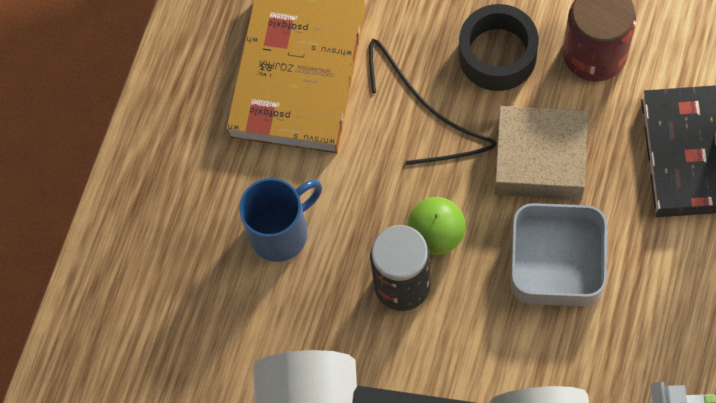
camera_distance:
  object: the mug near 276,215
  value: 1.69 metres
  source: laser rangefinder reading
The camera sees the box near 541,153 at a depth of 1.66 metres.
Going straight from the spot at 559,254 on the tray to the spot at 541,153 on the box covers 0.11 metres.
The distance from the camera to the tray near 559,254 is 1.66 metres.
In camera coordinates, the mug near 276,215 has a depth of 1.69 metres.
